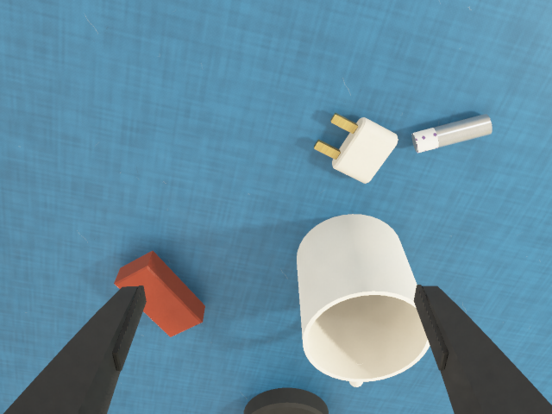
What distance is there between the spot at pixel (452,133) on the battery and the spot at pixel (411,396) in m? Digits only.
0.298
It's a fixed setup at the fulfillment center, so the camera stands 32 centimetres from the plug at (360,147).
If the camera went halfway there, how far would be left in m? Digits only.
0.16
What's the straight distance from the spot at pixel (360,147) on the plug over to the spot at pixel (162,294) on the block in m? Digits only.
0.192
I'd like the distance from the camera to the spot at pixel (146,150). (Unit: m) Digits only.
0.335
